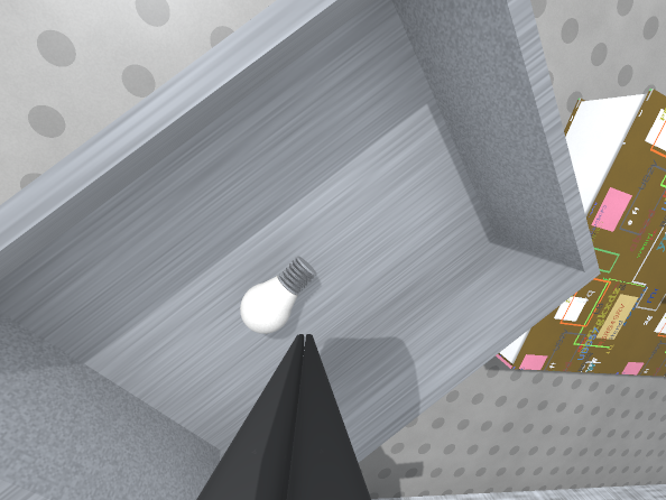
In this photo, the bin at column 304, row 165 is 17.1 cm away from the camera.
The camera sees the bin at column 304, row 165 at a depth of 17.1 cm.
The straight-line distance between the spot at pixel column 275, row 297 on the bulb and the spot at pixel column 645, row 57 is 31.3 cm.
